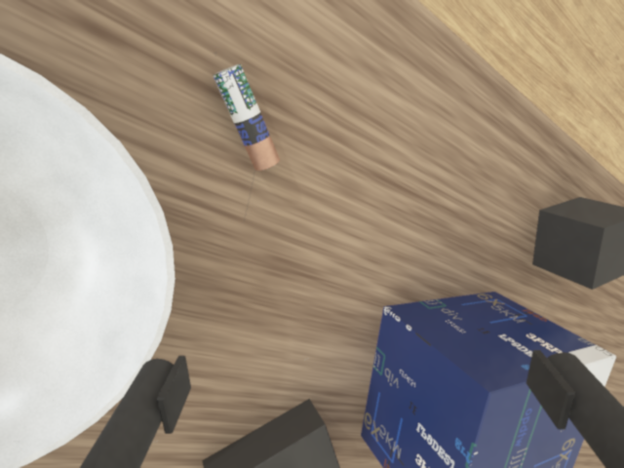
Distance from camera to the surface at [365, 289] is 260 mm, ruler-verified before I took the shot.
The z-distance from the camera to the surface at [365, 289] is 260 mm.
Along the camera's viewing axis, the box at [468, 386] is 205 mm out.
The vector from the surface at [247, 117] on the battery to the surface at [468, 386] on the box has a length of 176 mm.
